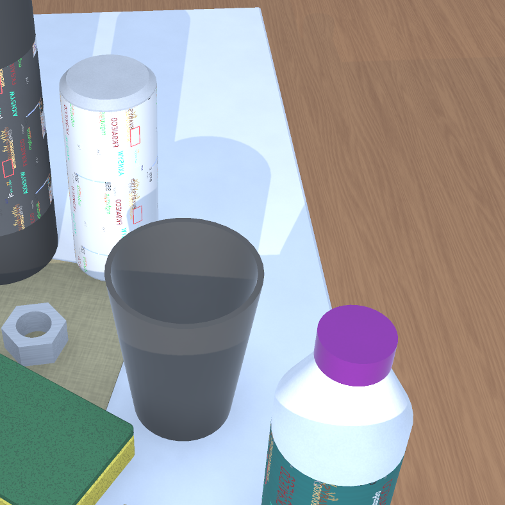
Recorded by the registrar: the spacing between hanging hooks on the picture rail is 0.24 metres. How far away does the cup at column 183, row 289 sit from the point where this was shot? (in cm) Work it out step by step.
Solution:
Physical size ≈ 6.8 cm
Endpoints: (112, 310), (247, 345)
Size in the image = √((247 - 112)² + (345 - 310)²) = 139 px
Focal length ≈ 940 px
Depth = focal length × physical size / size in the image = 940 × 6.8 / 139 = 46.0 cm
